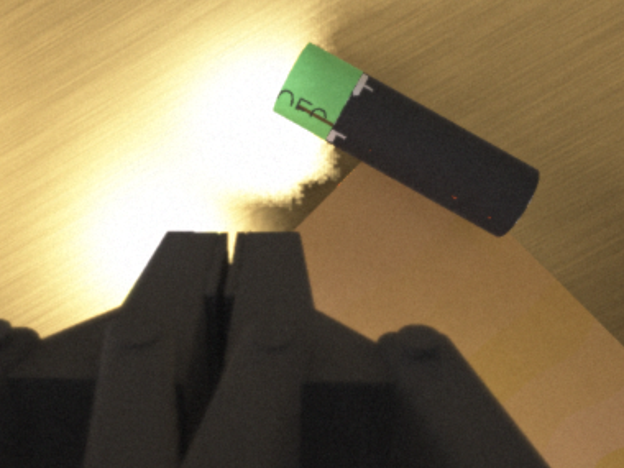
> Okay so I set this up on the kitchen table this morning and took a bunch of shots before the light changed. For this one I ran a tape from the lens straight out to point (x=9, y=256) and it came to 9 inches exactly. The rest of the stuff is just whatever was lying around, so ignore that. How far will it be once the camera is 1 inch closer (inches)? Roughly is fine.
8
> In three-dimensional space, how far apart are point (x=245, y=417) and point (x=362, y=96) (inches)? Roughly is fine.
6
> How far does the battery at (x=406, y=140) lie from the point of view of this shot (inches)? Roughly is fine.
8
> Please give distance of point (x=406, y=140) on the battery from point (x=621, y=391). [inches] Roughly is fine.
4
